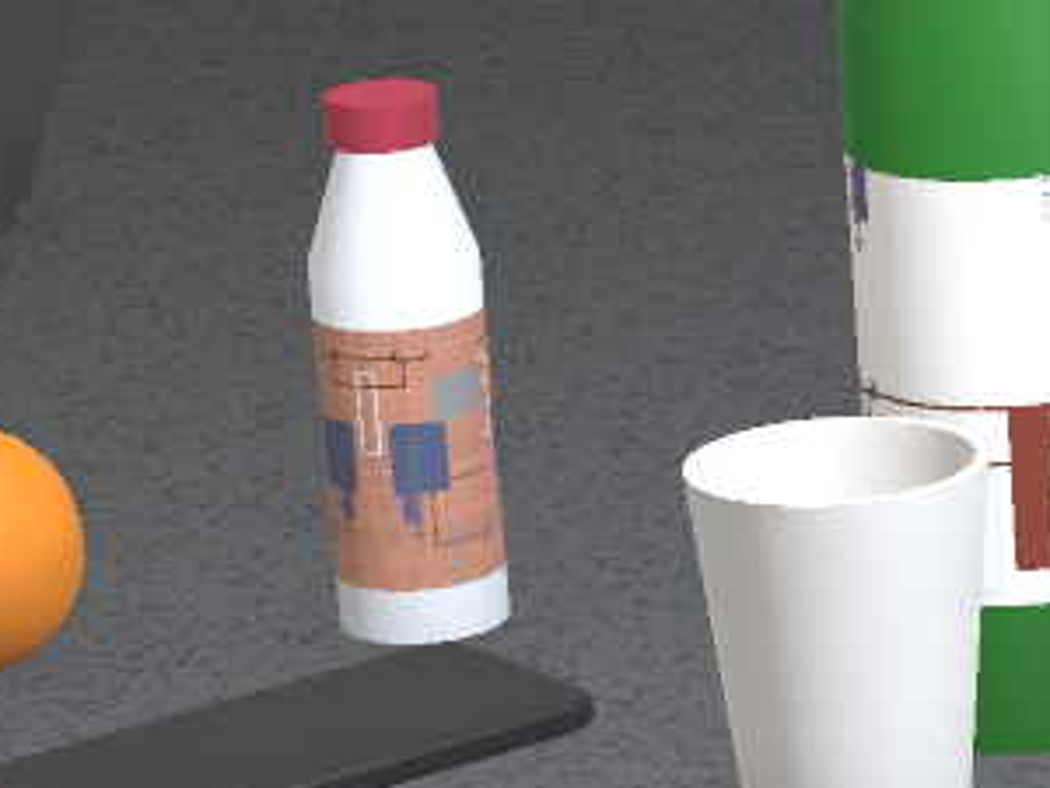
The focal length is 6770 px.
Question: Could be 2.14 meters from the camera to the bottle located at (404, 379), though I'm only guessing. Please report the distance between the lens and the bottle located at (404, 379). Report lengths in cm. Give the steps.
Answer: Actual span ≈ 4.5 cm
Endpoints: (320, 368), (487, 354)
Span in the image = √((487 − 320)² + (368 − 354)²) = 168 px
Distance = focal length × actual span / span in the image = 6770 × 4.5 / 168 = 181.3 cm
